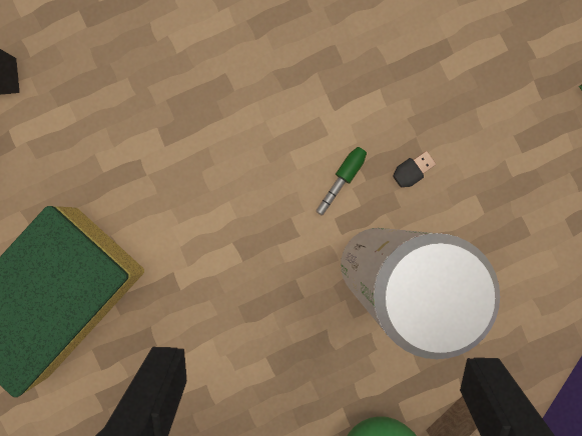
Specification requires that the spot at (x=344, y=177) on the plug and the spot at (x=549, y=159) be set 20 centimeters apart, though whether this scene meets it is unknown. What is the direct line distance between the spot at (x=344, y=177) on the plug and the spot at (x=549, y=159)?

15.1 centimeters

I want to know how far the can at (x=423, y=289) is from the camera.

17.6 centimeters

